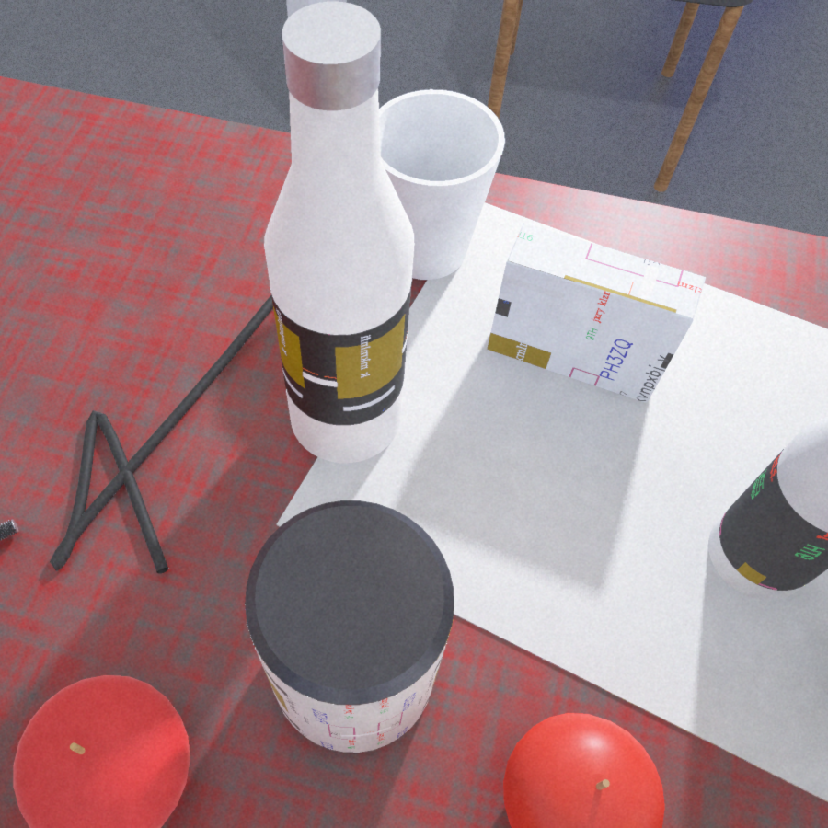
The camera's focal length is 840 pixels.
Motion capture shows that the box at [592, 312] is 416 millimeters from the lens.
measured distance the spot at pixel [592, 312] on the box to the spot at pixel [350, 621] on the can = 211 millimeters
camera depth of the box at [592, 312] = 416 millimeters
